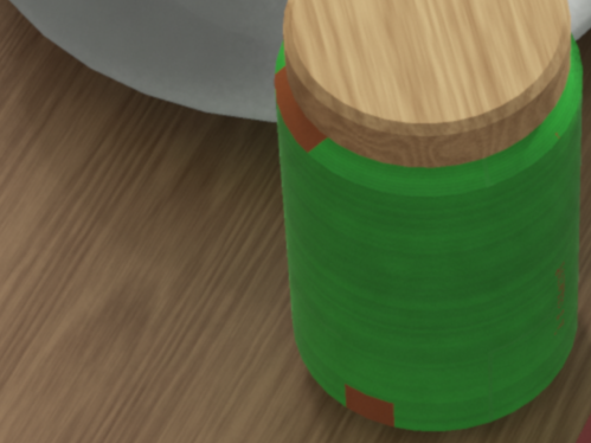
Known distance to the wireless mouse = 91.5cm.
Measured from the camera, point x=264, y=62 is 102cm away.
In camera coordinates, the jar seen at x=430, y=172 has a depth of 87.7cm.
